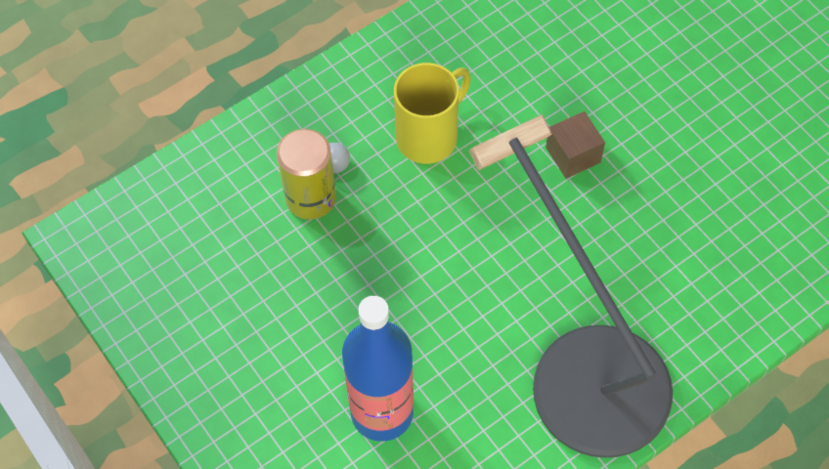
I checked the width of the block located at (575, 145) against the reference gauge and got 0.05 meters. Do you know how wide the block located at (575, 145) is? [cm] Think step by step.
Actual span = 5.0 cm (given)
Answer: 5.0 cm
